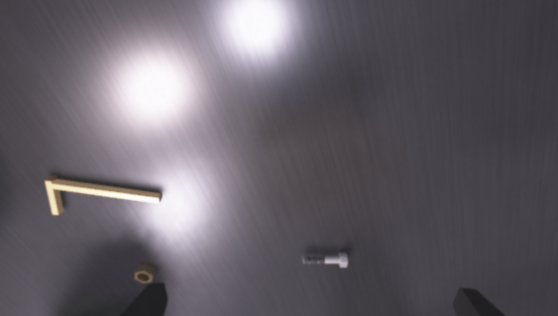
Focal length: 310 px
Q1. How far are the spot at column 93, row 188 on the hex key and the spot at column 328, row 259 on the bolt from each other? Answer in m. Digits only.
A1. 0.124

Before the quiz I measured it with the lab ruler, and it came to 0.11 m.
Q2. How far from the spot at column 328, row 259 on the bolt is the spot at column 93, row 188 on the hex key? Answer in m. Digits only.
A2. 0.11

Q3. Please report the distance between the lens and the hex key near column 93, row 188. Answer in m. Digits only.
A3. 0.134

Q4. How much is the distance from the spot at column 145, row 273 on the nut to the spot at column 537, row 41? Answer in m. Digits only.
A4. 0.196

